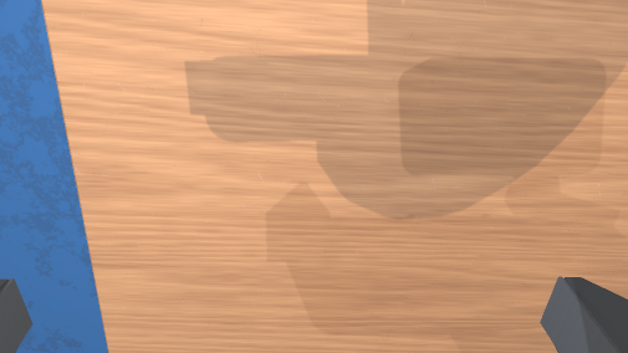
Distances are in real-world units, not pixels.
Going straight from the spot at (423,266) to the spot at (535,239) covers 11.5 cm.
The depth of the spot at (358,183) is 41.6 cm.
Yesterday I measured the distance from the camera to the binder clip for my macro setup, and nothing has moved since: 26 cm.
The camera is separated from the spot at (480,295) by 50.4 cm.
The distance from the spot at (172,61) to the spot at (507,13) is 26.3 cm.
